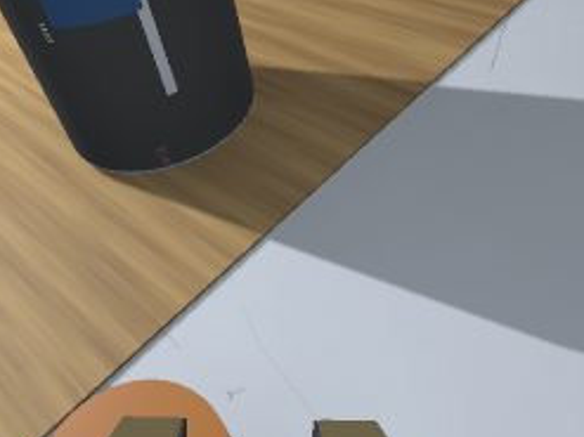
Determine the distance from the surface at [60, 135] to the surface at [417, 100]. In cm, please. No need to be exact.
Straight line: 14 cm.
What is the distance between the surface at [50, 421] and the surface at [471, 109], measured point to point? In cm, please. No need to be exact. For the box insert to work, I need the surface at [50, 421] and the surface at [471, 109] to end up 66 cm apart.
It's about 17 cm.
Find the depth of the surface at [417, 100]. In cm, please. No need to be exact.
It's 22 cm away.
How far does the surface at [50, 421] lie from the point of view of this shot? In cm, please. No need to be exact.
15 cm, roughly.
